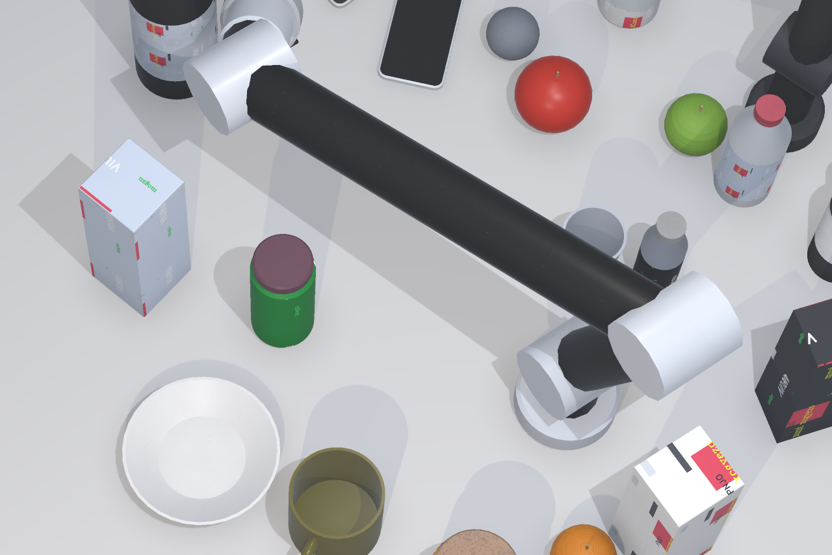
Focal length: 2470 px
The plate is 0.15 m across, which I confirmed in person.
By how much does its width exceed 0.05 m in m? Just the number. 0.1
